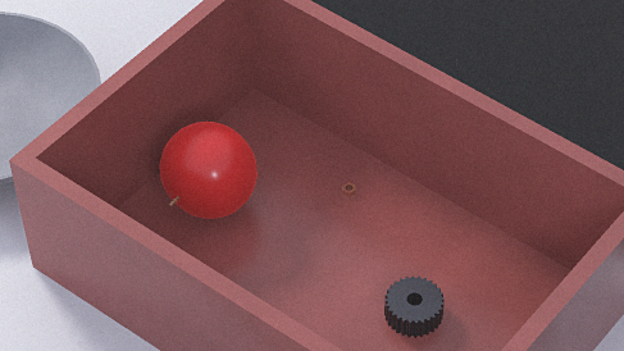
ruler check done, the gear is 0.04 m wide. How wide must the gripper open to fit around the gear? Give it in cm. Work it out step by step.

Actual size ≈ 4.0 cm (your figure)
There's nothing to calculate: the width is 4.0 cm.
